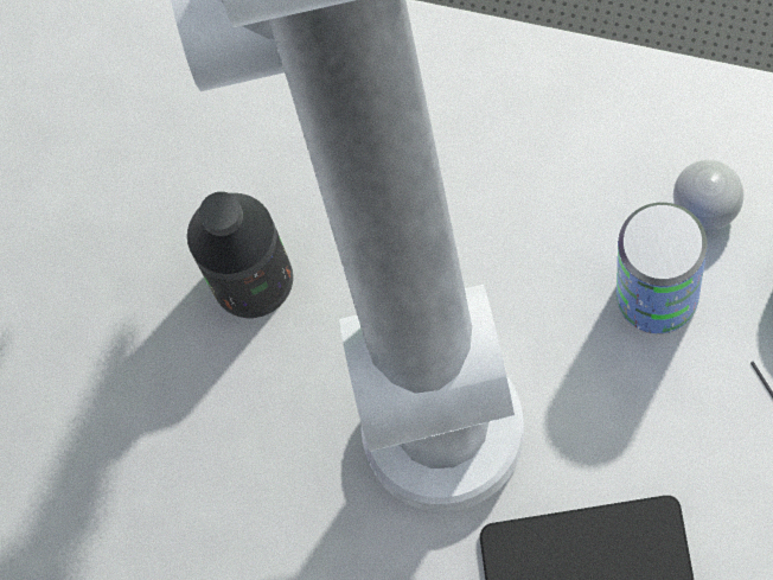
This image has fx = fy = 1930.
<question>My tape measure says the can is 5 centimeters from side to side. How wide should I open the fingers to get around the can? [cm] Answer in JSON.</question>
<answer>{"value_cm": 5}</answer>
